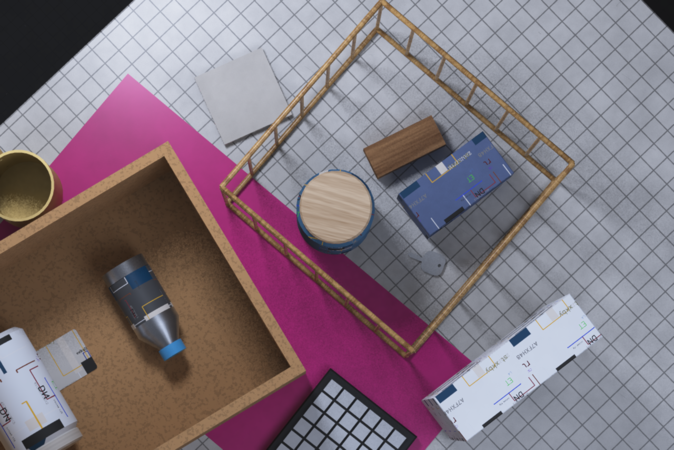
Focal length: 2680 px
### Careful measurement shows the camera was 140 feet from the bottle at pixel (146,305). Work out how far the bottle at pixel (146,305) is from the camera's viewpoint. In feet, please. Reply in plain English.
Roughly 10.2 feet. The 140 feet figure must have the wrong number or unit.

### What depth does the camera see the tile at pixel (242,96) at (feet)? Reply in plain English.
About 10.4 feet from the camera.

